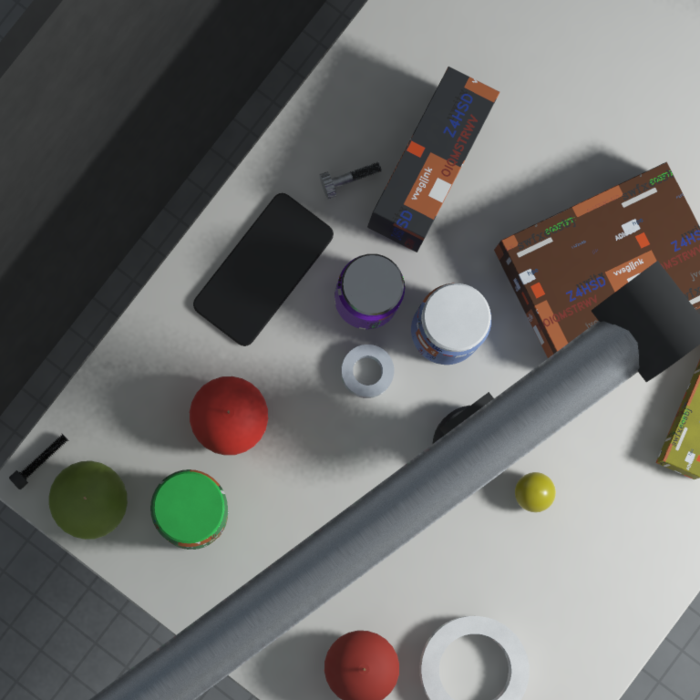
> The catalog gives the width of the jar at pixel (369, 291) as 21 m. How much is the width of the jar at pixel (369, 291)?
It looks closer to 0.07 m, so I'd double-check that 21 m.
